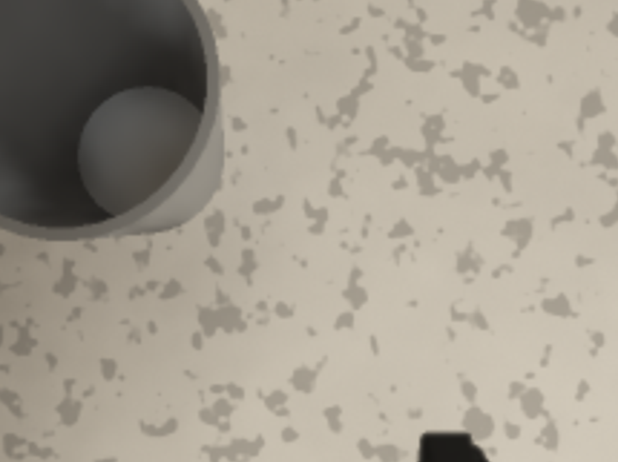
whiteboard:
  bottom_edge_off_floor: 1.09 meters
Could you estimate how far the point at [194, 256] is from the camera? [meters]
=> 0.31 meters
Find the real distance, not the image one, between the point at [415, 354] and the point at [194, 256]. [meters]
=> 0.08 meters
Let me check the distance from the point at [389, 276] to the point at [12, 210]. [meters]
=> 0.13 meters
